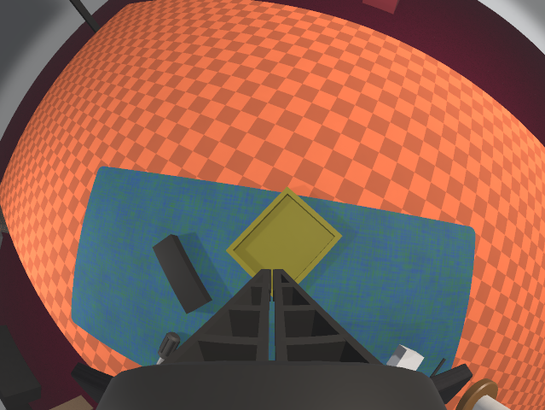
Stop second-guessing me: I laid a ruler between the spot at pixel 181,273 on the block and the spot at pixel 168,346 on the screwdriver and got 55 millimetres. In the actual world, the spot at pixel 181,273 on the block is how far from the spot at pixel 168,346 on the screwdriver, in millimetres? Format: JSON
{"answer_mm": 55}
